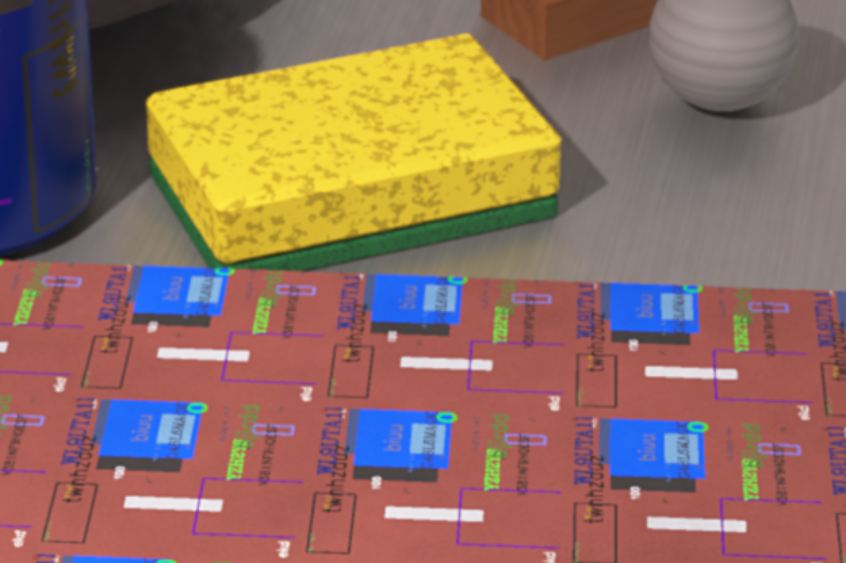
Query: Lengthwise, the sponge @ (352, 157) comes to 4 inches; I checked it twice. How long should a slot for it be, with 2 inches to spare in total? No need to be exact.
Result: 6 inches
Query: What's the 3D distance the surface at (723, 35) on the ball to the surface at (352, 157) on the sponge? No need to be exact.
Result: approx. 4 inches
